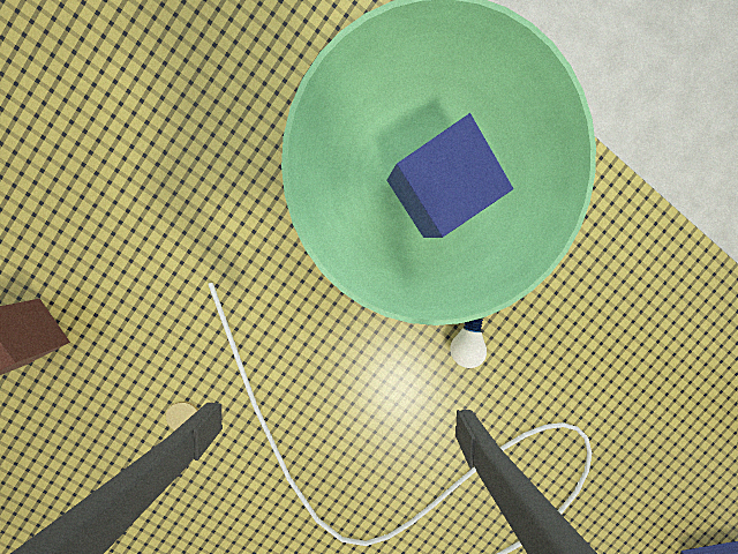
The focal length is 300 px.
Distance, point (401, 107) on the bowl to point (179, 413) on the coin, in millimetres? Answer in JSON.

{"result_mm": 257}

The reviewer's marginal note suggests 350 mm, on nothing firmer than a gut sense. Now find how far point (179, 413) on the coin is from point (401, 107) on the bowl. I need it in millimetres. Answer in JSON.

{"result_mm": 257}

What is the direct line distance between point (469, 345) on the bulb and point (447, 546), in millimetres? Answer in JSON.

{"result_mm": 178}

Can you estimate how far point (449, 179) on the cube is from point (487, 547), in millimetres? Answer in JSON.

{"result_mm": 290}

